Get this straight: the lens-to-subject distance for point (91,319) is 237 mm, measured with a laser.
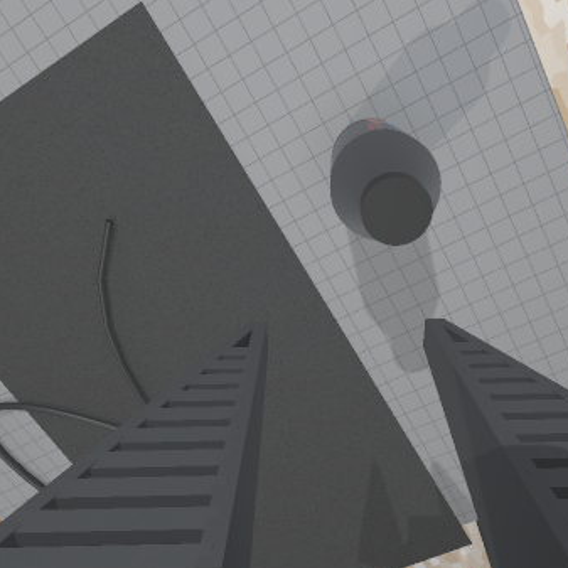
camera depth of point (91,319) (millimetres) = 237
